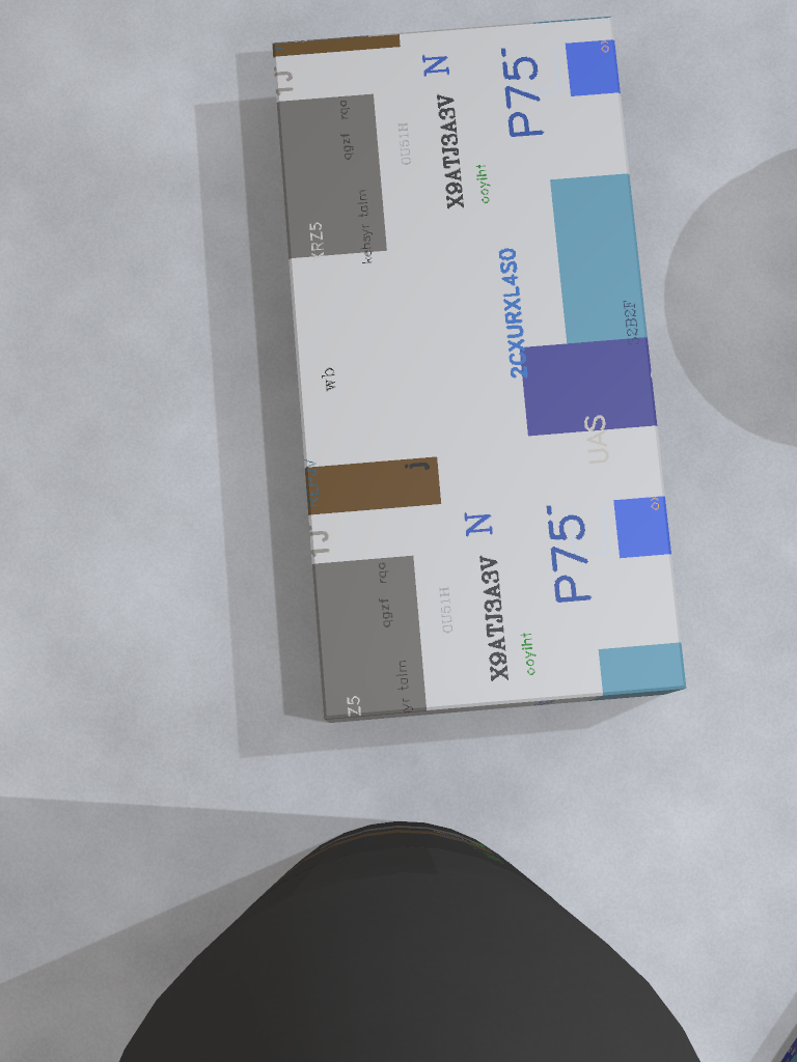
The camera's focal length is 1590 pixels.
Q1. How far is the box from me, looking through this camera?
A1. 432 mm.

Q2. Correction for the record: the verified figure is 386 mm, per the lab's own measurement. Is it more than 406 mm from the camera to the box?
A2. No.

